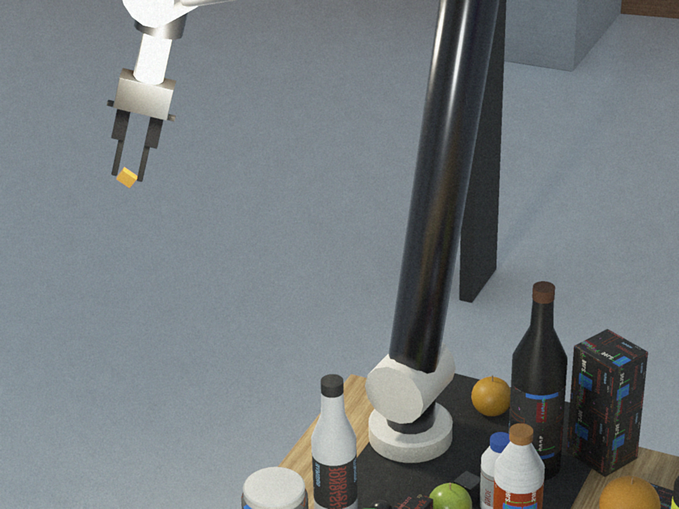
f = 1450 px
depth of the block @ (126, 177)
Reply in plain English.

Relative to the camera, the block @ (126, 177) sits at a depth of 2.21m.

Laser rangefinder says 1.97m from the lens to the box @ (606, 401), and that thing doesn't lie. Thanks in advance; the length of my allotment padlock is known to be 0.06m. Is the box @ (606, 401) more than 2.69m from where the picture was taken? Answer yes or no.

no

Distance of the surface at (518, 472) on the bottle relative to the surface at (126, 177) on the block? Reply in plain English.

The vector from the surface at (126, 177) on the block to the surface at (518, 472) on the bottle has a length of 0.75m.

